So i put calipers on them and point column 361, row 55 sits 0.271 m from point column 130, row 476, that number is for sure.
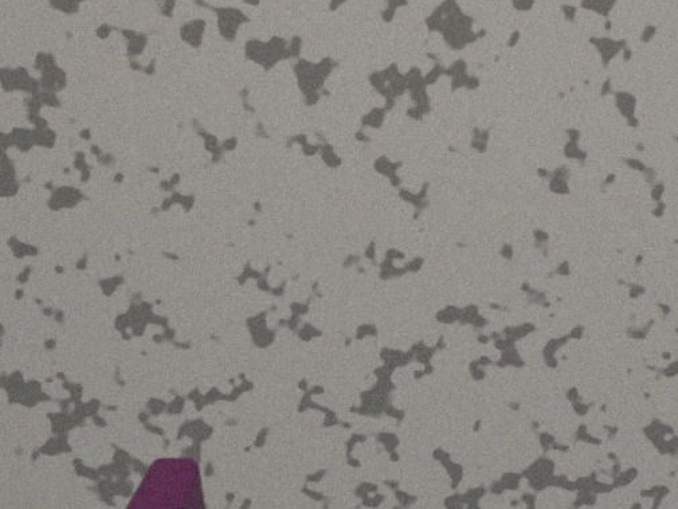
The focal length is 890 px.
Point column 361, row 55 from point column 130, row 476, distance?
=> 0.271 m.
